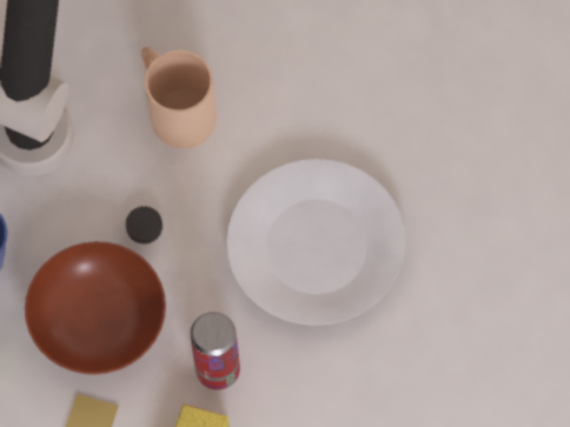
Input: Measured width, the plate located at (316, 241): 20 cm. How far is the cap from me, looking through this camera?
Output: 359 cm
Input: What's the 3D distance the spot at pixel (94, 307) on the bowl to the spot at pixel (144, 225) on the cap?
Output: 11 cm
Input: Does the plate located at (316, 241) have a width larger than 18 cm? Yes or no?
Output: Yes
